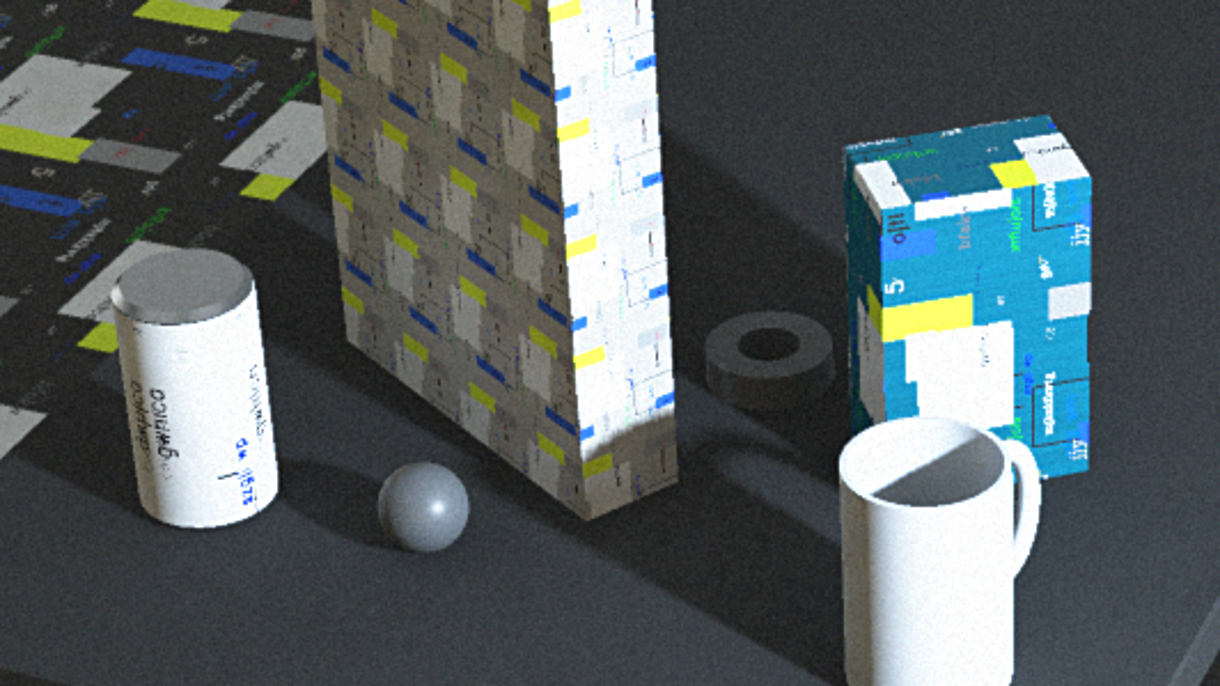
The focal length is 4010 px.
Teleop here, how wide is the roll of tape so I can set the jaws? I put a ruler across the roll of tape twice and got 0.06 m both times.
0.06 m
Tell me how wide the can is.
0.06 m
